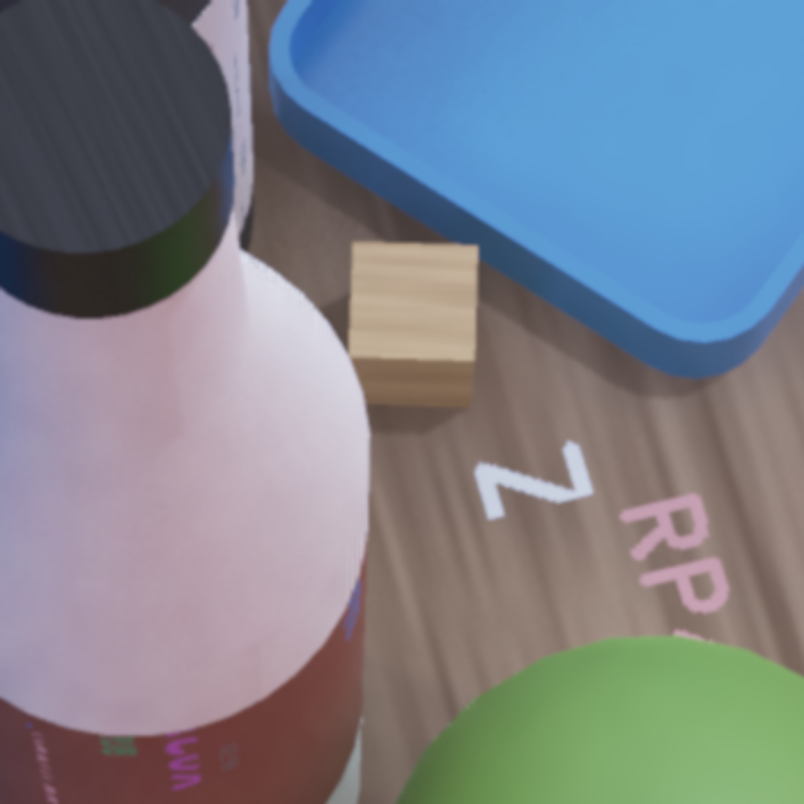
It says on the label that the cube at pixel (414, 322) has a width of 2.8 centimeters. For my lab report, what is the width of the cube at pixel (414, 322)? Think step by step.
Actual span = 2.8 cm (as stated)
No estimate is needed, so the answer is 2.8 cm.
